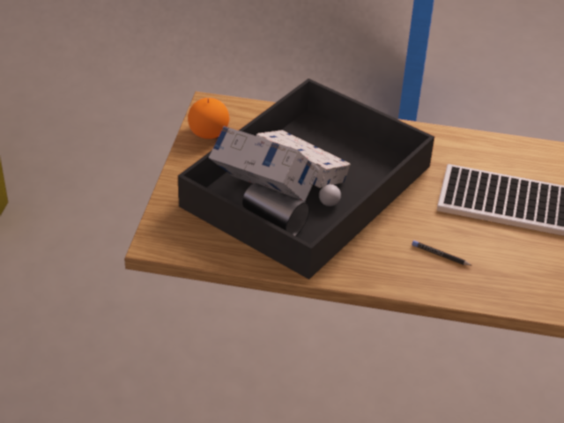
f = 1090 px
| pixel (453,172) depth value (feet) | 7 |
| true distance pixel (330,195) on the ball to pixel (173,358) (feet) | 3 |
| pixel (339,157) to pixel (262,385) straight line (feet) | 3 |
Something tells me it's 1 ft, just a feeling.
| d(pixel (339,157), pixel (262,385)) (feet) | 3 |
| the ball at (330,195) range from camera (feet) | 7 |
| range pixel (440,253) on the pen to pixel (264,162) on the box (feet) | 1 |
